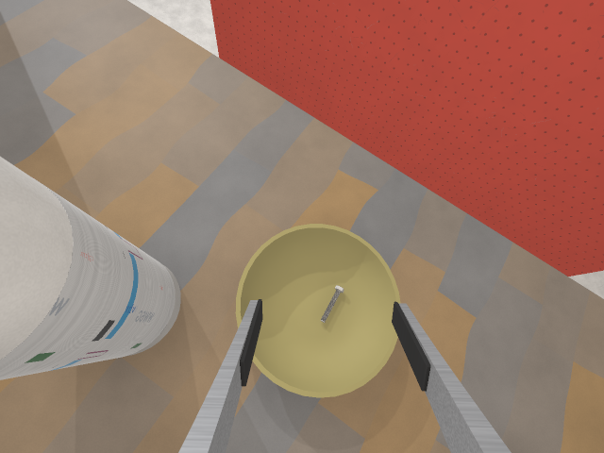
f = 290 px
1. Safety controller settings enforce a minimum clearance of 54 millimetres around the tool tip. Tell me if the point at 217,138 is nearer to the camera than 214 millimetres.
no
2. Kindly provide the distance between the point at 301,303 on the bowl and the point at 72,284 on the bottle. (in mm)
152
